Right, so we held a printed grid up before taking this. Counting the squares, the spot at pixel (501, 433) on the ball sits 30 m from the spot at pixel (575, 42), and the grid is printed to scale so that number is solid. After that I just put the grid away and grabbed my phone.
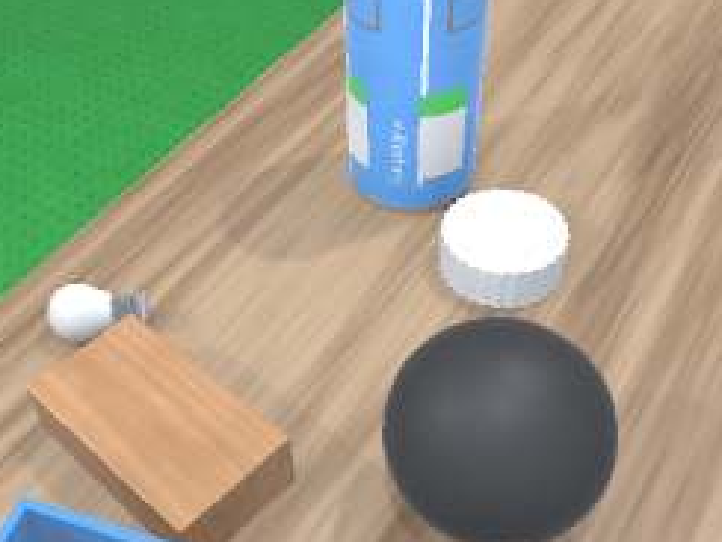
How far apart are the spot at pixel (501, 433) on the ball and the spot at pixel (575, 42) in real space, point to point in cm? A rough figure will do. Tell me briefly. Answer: Roughly 30 cm. The 30 m figure must have the wrong number or unit.
